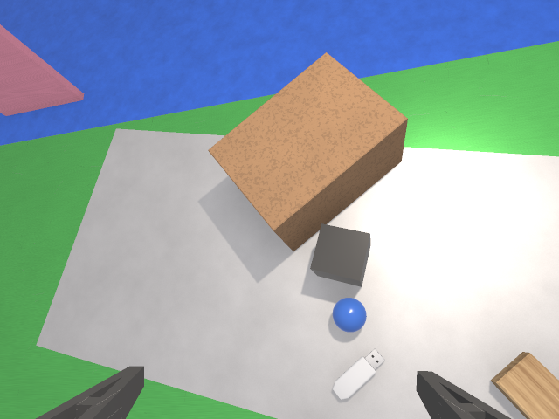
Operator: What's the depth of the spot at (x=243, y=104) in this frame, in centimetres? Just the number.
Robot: 43.4
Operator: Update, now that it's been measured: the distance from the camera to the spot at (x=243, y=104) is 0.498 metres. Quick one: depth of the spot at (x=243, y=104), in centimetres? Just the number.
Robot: 49.8
